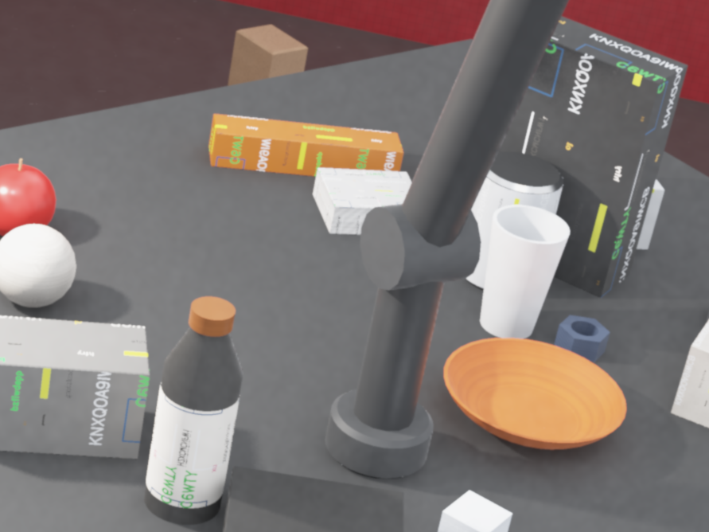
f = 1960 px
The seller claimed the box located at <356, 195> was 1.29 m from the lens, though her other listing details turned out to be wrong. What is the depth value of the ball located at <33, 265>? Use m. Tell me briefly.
Along the camera's viewing axis, the ball located at <33, 265> is 1.54 m out.
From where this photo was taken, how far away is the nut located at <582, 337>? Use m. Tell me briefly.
In camera coordinates, the nut located at <582, 337> has a depth of 1.66 m.
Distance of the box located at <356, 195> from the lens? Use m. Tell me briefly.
The depth of the box located at <356, 195> is 1.79 m.
